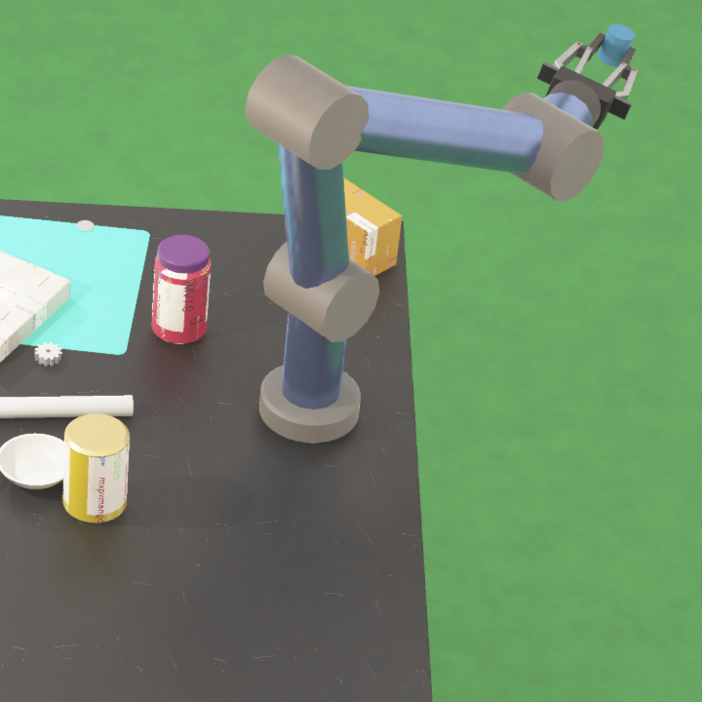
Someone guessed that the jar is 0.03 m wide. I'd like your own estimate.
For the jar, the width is 0.07 m.
